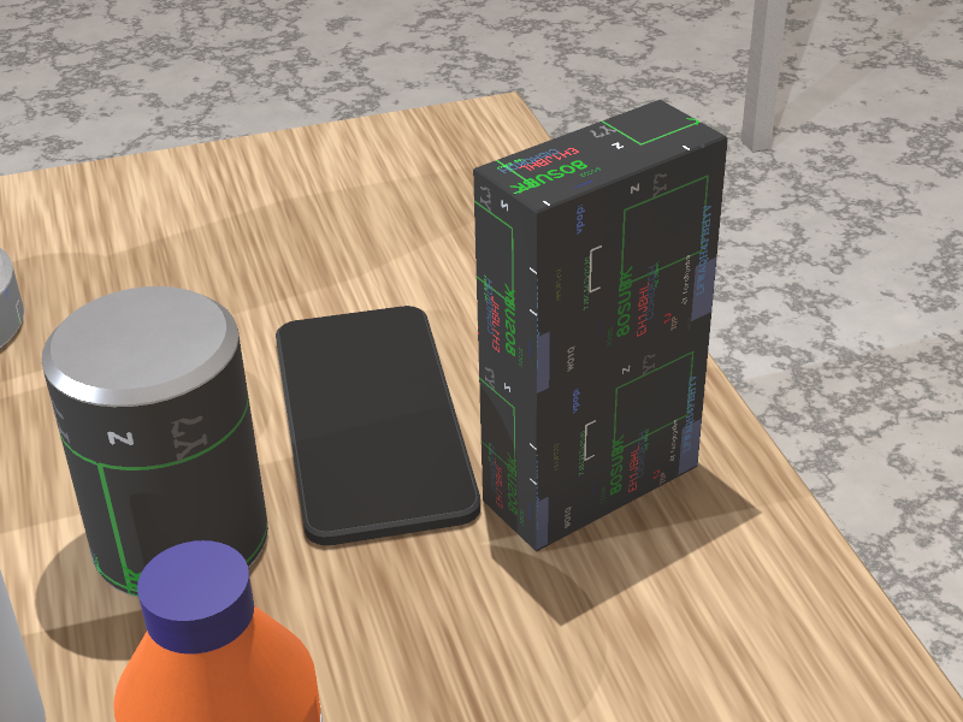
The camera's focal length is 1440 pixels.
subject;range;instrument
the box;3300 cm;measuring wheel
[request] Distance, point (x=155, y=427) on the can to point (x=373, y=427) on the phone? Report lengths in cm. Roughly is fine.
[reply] That's roughly 15 cm.
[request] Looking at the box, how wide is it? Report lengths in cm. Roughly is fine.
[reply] About 10 cm across.
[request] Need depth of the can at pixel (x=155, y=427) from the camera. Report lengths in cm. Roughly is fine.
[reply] Roughly 53 cm from the viewpoint.
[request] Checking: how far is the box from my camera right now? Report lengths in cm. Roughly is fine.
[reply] 3300 cm can't be right. It looks like about 55 cm.
